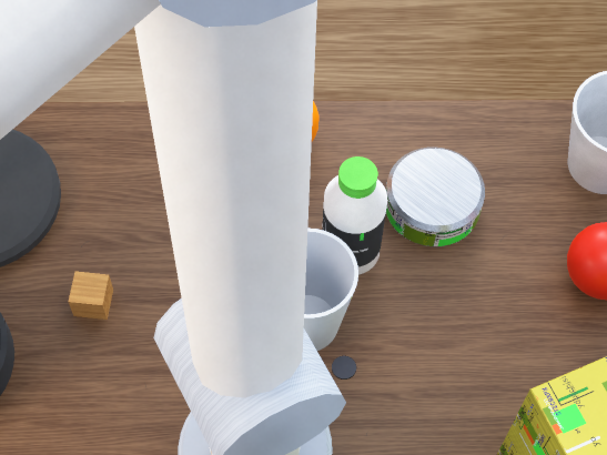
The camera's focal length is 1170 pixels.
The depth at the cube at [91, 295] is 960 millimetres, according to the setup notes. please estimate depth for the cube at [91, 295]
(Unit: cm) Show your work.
Distance from the camera = 96.0 cm (from the question)
Answer: 96.0 cm
